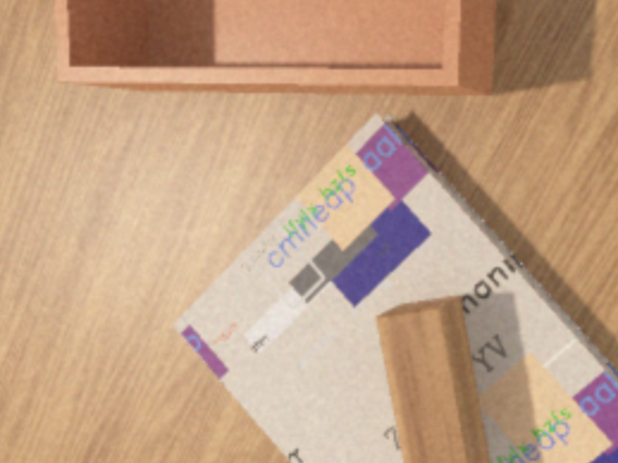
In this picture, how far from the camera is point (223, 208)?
47 centimetres
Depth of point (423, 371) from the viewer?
38.2 centimetres
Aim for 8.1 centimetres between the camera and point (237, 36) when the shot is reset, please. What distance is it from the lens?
45.8 centimetres
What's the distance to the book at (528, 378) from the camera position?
40.3 centimetres
